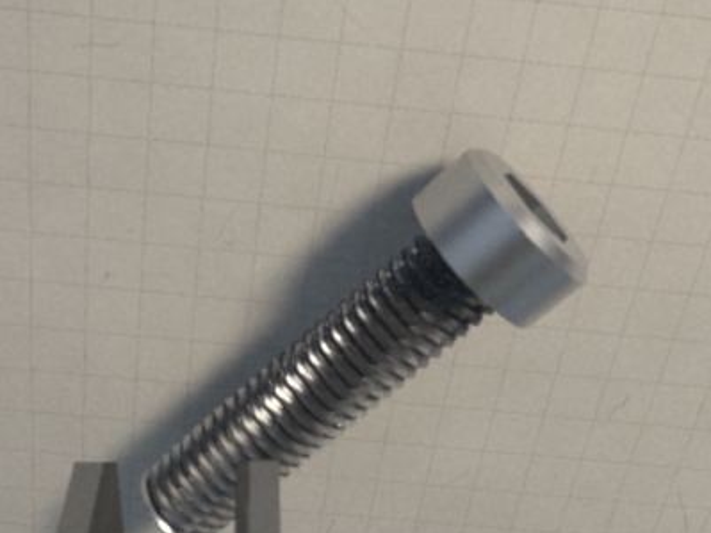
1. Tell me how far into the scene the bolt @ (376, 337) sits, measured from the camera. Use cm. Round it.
around 14 centimeters
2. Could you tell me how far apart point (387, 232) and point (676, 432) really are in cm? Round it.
around 7 centimeters
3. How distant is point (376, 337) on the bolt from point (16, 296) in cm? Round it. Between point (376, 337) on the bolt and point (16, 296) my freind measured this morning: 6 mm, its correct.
About 6 centimeters, going by the photo. Is 6 mm a typo?
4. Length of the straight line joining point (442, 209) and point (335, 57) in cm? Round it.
around 3 centimeters
